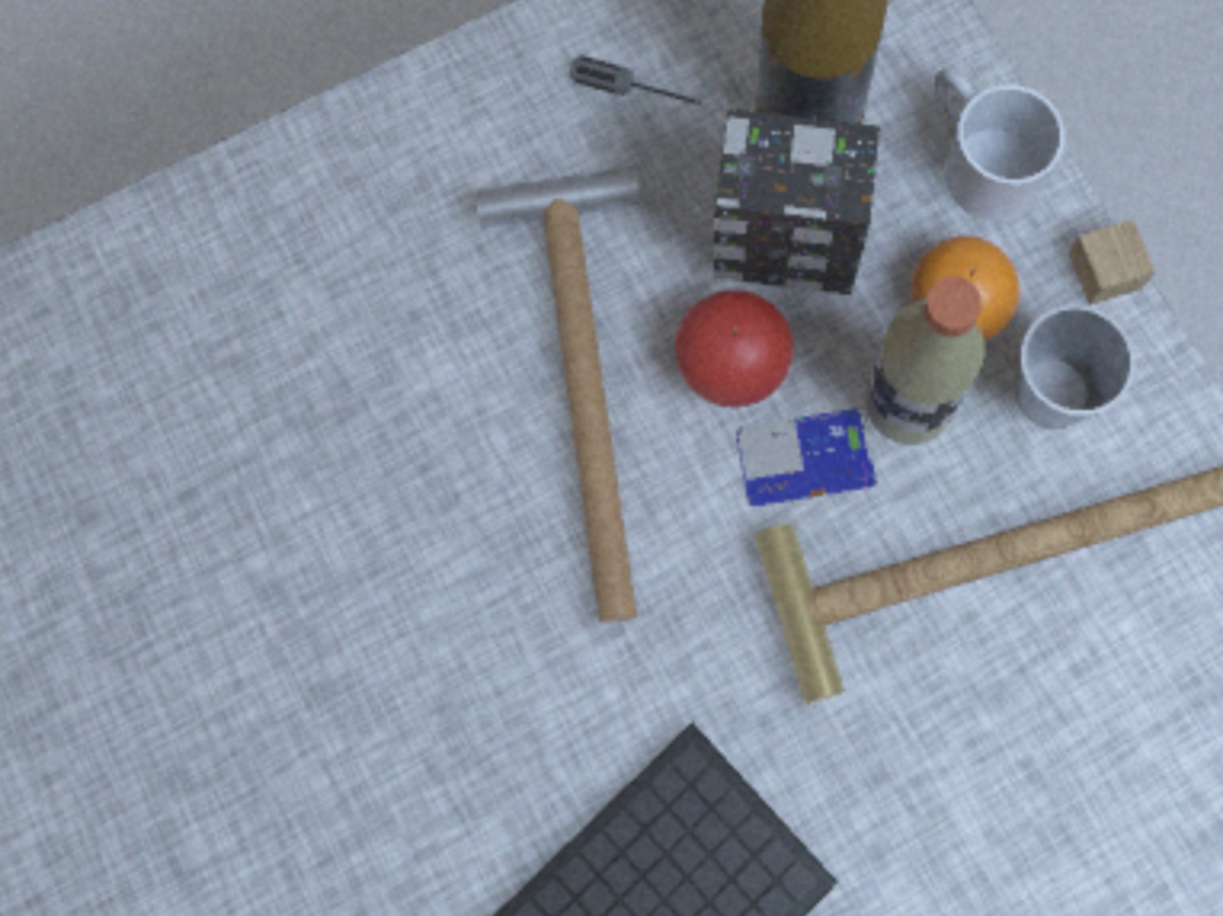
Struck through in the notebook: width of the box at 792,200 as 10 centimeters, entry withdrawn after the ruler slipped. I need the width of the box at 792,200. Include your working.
Depth ~ 111.1 cm
Endpoints: (719, 193), (869, 211)
Apparent size = sqrt((869 - 719)**2 + (211 - 193)**2) = 151 px
Focal length ~ 1830 px
Real size = depth * apparent size / focal length = 111.1 * 151 / 1830 = 9.2 cm
